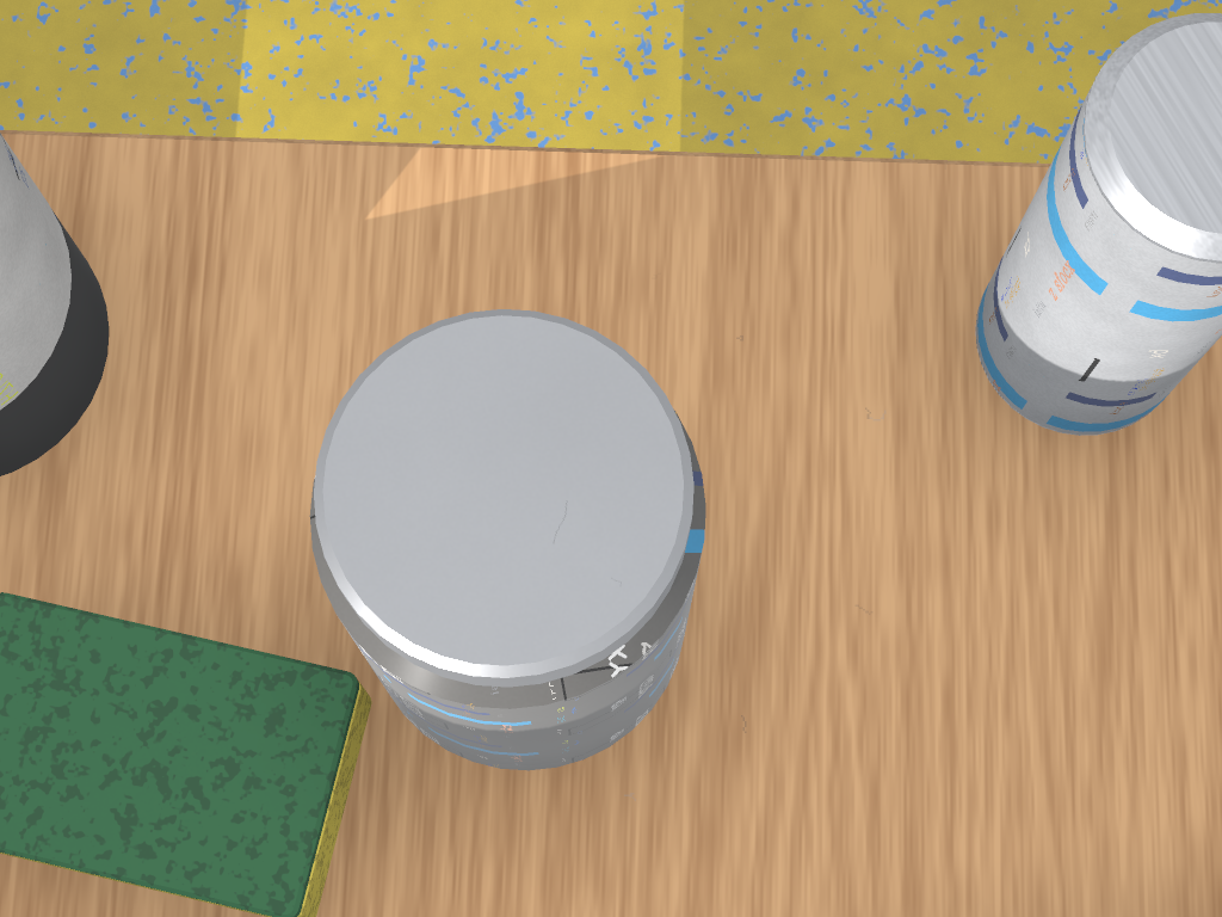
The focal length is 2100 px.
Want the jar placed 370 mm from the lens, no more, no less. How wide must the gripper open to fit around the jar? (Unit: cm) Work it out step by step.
Distance ≈ 40.4 cm
Opposite edges: (356, 641), (683, 425)
Span in the image = √((683 − 356)² + (641 − 425)²) = 392 px
Actual span = distance × span in the image ÷ focal length = 40.4 × 392 ÷ 2100 = 7.5 cm
